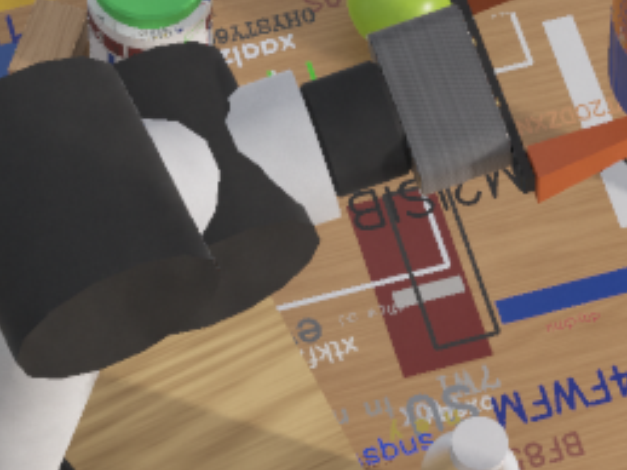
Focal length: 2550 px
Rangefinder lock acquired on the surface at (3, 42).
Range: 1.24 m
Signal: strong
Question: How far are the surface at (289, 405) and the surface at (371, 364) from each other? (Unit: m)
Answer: It comes to 0.04 m.

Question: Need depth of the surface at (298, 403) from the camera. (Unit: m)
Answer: The depth is 1.17 m.

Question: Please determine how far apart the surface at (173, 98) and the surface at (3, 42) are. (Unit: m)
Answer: I get 0.32 m.

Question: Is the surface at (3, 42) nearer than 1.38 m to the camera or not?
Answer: Yes.

